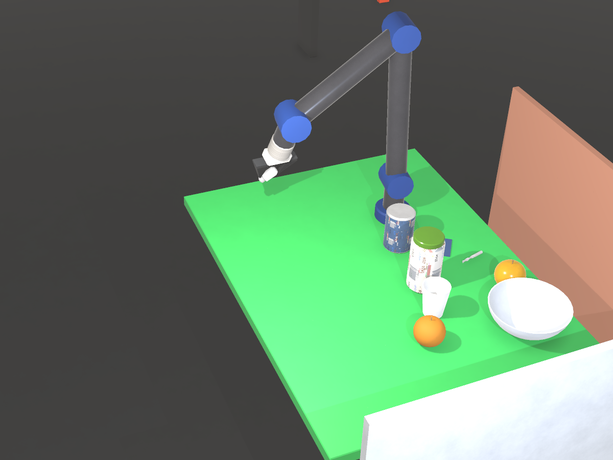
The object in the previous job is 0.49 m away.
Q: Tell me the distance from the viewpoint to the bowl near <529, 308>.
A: Seen from the camera, the bowl near <529, 308> lies at a depth of 2.26 m.
